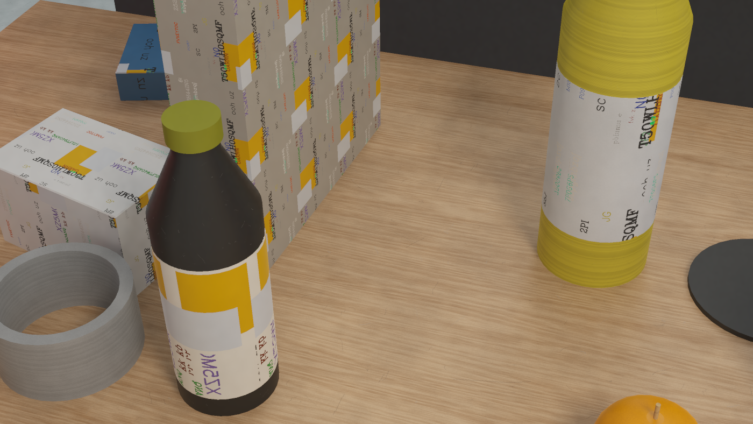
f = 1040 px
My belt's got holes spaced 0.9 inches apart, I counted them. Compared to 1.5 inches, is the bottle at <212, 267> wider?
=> yep
